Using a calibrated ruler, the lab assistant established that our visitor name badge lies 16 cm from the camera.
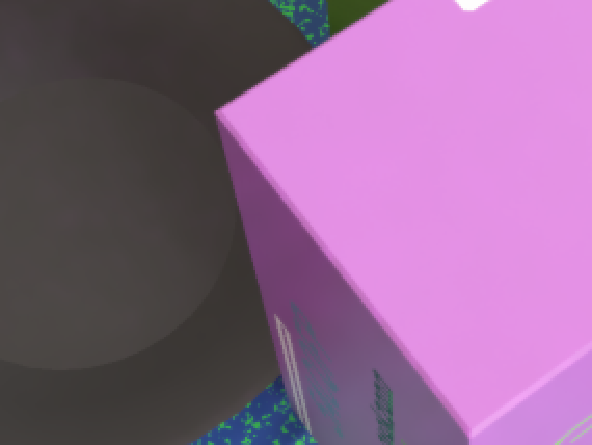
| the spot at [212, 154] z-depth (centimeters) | 39.8 |
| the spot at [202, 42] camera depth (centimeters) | 40.2 |
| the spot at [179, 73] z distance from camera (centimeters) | 40.4 |
